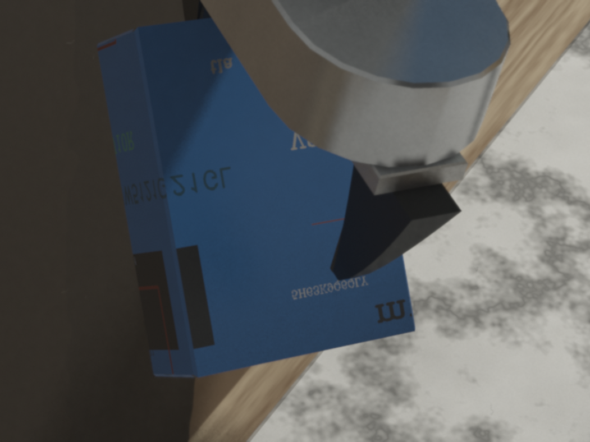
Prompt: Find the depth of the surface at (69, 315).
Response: The range from the camera to the surface at (69, 315) is 1.508 m.

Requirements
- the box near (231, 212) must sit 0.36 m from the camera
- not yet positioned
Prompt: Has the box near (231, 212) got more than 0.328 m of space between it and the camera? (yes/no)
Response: yes

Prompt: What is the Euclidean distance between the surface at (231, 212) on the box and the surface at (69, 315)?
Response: The distance from the surface at (231, 212) on the box to the surface at (69, 315) is 1.018 m.

